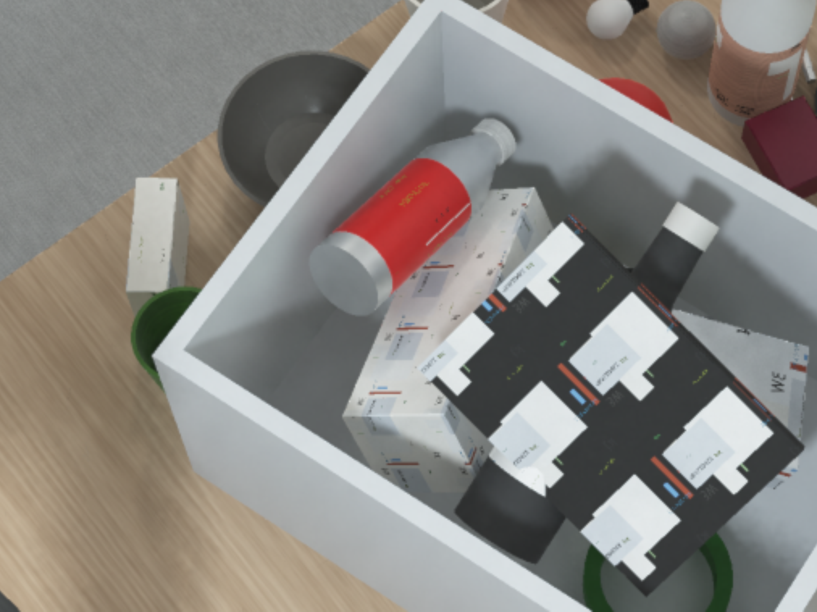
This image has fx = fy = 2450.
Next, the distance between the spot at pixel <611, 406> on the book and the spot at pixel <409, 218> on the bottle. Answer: About 0.19 metres.
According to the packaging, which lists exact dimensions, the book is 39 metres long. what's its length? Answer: 39 metres can't be right. It looks like about 0.19 metres.
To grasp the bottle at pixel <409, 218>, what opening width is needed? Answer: About 0.05 metres.
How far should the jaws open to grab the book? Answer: About 0.12 metres.
